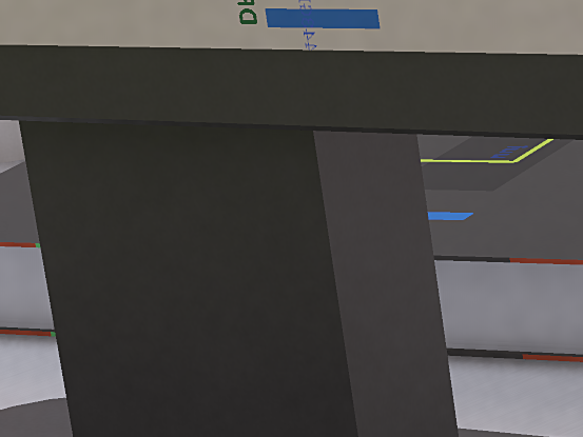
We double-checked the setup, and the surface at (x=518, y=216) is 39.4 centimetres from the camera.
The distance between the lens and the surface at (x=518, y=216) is 39.4 centimetres.
